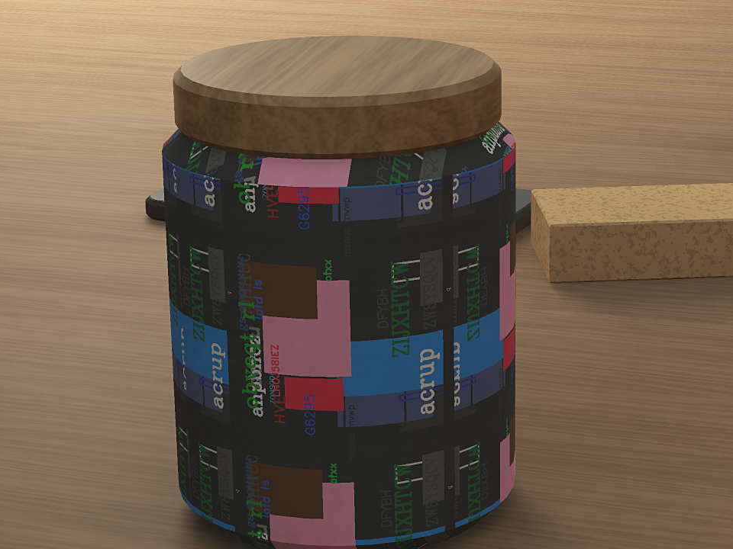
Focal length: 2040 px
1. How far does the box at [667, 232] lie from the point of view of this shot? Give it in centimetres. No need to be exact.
The box at [667, 232] sits about 71 cm away.
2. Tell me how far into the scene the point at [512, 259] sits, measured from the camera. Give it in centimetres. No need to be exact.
Roughly 51 cm.
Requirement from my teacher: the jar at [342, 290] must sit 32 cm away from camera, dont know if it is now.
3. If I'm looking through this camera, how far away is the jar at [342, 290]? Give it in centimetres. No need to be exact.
The depth is 48 cm.
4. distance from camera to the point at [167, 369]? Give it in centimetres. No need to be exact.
64 cm, roughly.
